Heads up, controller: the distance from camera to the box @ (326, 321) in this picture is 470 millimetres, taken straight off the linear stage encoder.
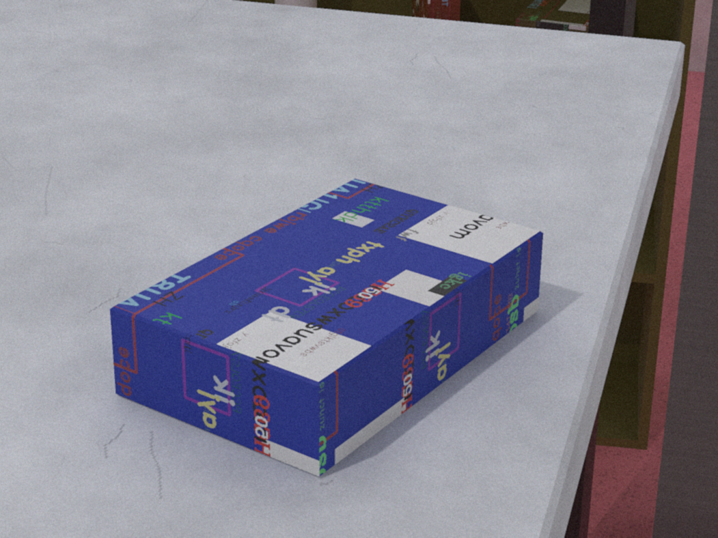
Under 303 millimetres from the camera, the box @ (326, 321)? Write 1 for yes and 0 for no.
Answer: 0
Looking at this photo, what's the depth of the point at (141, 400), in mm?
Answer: 485 millimetres
